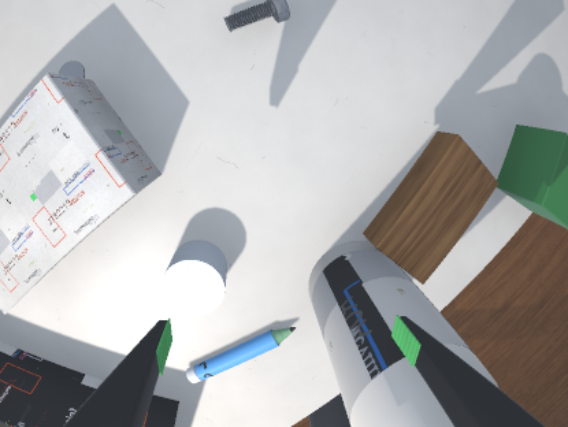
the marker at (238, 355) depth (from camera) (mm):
217
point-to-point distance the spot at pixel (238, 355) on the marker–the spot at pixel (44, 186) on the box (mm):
168
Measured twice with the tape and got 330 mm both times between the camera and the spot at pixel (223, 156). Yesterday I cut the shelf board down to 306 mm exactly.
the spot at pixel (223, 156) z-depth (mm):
330
